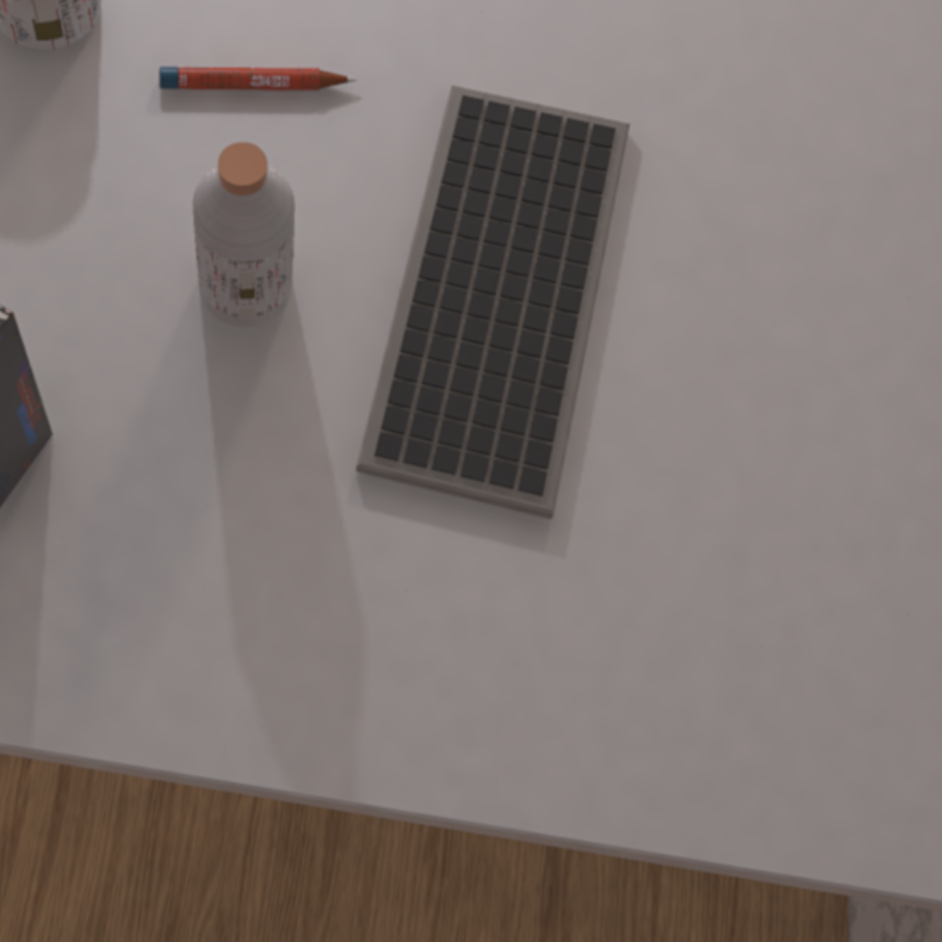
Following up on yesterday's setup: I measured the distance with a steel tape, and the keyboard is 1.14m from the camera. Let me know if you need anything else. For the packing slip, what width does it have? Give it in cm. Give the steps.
Distance from the camera ≈ 114.0 cm (as stated)
Endpoints: (404, 277), (591, 321)
Span in the image = √((591 - 404)² + (321 - 277)²) = 192 px
Focal length ≈ 1690 px
Real span = distance from the camera × span in the image / focal length = 114.0 × 192 / 1690 = 13.0 cm
